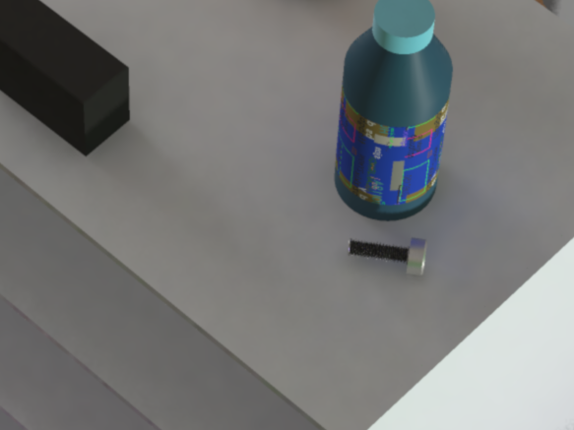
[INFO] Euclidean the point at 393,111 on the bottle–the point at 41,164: 0.7 feet
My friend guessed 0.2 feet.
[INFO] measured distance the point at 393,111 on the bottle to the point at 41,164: 0.7 feet
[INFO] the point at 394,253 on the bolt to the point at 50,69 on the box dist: 0.7 feet
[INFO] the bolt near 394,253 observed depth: 4.5 feet
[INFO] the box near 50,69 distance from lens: 4.6 feet
